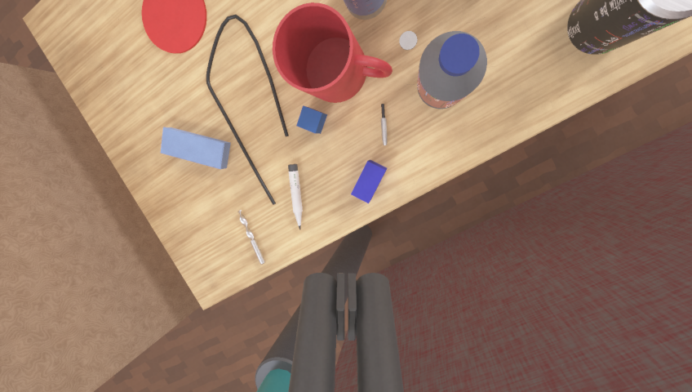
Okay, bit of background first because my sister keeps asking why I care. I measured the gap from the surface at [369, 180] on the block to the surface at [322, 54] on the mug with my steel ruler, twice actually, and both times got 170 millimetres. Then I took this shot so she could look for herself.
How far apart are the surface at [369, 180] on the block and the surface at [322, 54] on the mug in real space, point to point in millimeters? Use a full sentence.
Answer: The straight-line distance between the surface at [369, 180] on the block and the surface at [322, 54] on the mug is 170 millimetres.
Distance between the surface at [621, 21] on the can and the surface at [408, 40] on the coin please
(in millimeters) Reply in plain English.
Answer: Straight-line distance, the surface at [621, 21] on the can to the surface at [408, 40] on the coin: 200 millimetres.
